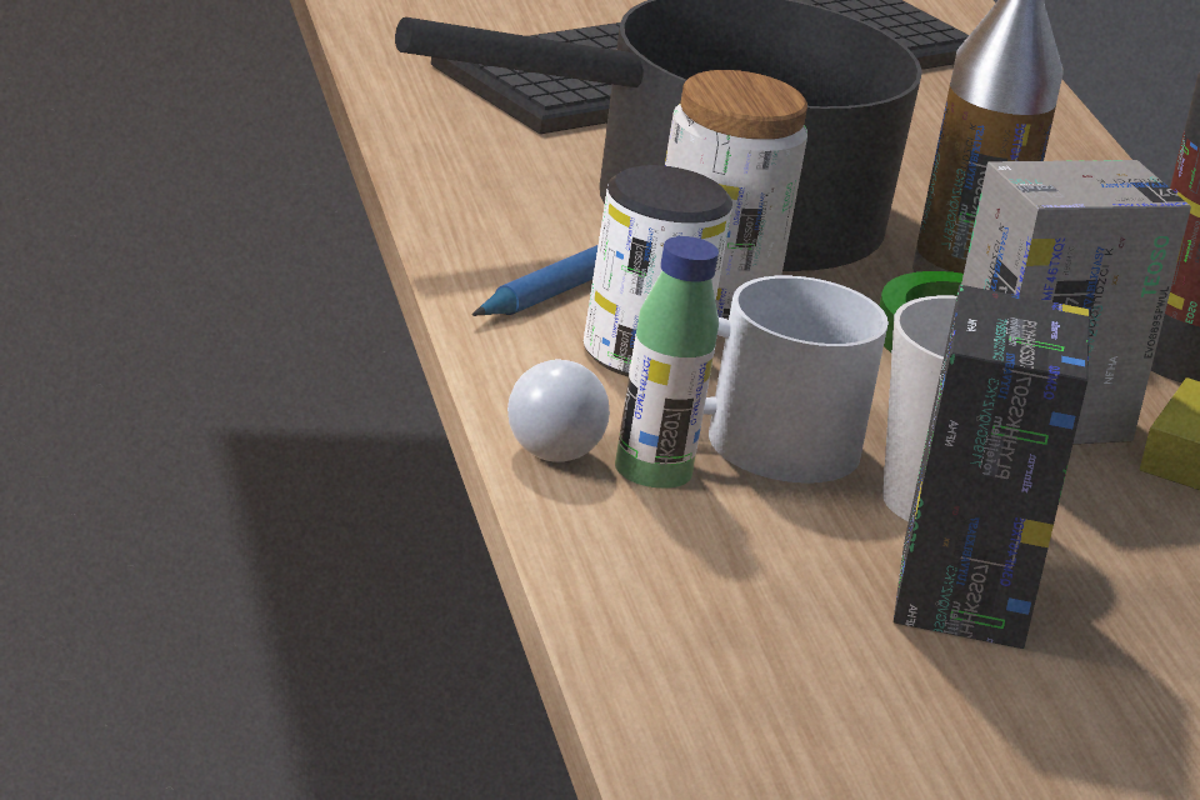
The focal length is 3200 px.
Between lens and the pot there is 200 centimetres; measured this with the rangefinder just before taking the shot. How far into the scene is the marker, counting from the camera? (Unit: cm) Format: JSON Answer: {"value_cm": 178}
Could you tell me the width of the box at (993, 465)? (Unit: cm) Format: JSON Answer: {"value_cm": 7}
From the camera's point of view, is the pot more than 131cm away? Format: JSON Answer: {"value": true}
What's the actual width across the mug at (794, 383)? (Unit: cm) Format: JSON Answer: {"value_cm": 8}
